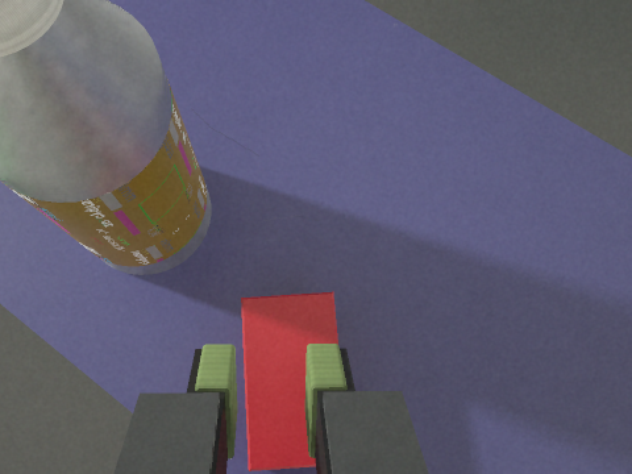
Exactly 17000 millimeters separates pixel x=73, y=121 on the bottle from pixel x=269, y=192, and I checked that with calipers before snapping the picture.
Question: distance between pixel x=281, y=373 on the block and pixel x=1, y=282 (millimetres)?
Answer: 127 millimeters

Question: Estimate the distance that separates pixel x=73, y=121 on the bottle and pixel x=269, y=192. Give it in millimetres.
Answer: About 124 millimeters, going by the photo. Is 17000 millimeters a typo?

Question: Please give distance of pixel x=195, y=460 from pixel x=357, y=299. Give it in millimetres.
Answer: 123 millimeters

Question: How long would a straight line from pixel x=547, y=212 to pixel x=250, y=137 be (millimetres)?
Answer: 135 millimeters

